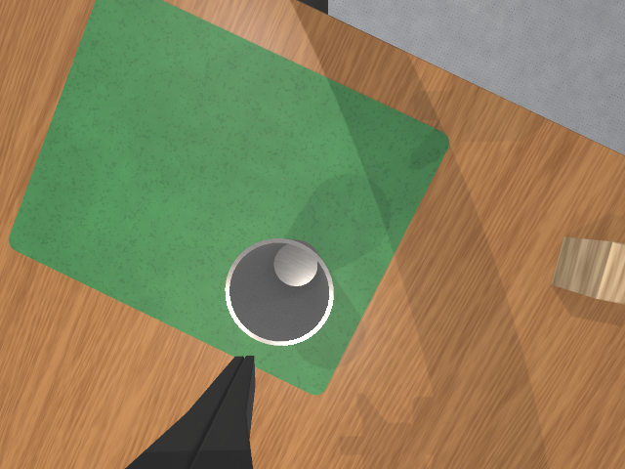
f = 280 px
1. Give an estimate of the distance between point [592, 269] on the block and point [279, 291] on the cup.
around 291 millimeters
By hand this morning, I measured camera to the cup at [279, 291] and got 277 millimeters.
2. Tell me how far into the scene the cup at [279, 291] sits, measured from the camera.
277 millimeters
